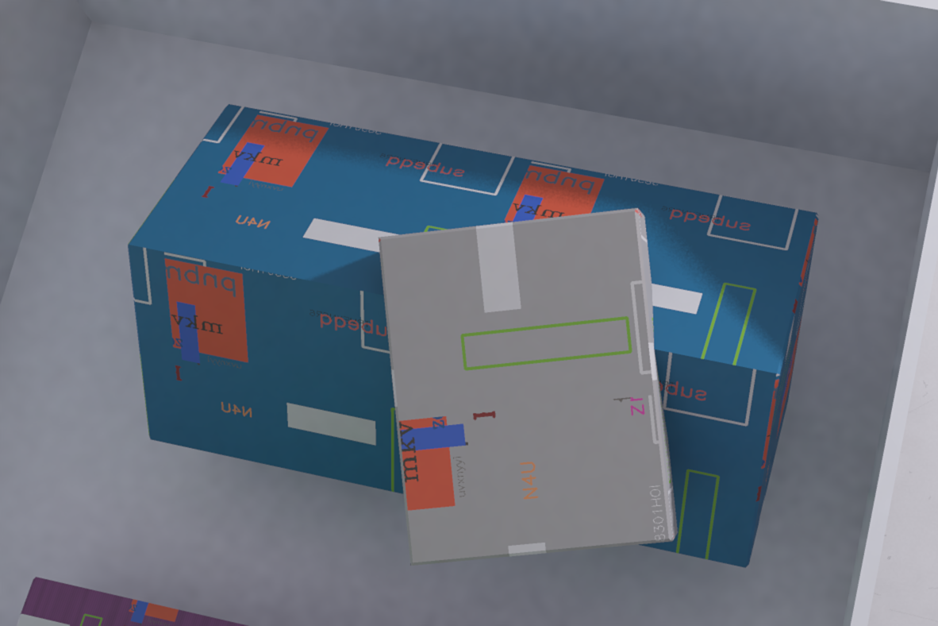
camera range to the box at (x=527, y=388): 509 millimeters.
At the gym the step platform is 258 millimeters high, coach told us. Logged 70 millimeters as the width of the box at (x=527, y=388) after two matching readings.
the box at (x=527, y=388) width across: 70 millimeters.
